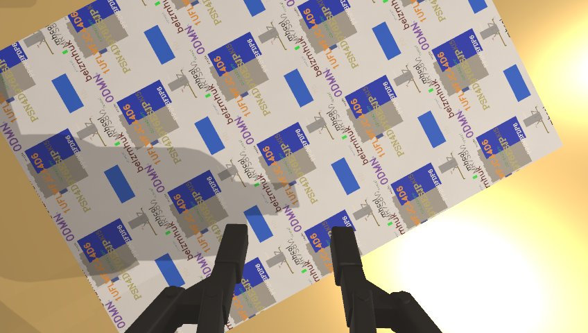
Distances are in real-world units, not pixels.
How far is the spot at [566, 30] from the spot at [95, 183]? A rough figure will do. 30 cm
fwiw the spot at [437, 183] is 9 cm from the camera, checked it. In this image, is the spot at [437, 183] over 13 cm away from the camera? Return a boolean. False
